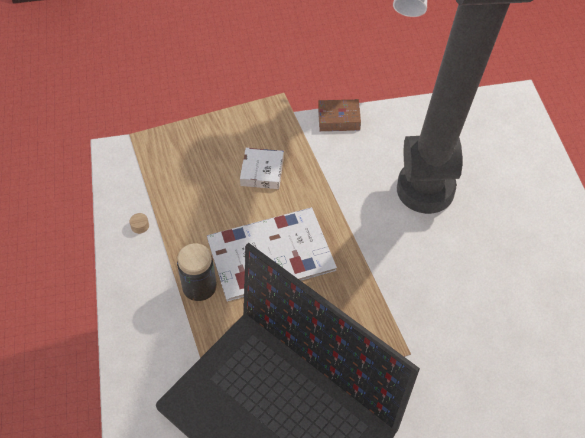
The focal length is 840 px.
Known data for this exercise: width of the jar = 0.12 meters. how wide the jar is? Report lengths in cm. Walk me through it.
Real size = 12.0 cm (your figure)
No estimate is needed, so the answer is 12.0 cm.
